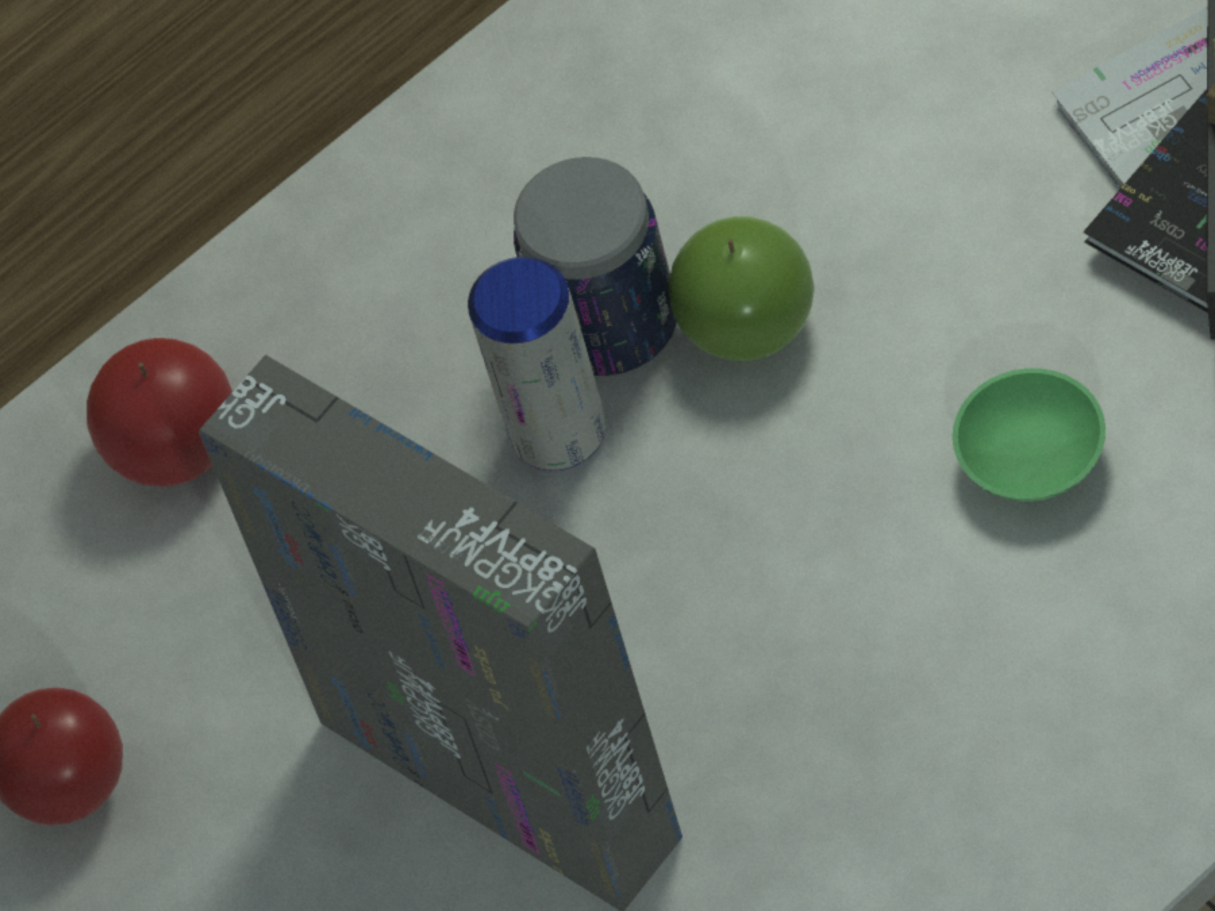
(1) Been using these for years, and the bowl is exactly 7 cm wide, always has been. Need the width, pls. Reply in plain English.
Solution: Using the given value, 7 cm.
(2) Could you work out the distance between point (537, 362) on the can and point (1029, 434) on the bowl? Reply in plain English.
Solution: Straight line: 24 cm.
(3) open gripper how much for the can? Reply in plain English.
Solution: 5 cm wide.
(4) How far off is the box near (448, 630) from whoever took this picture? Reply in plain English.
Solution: That's 205 cm.
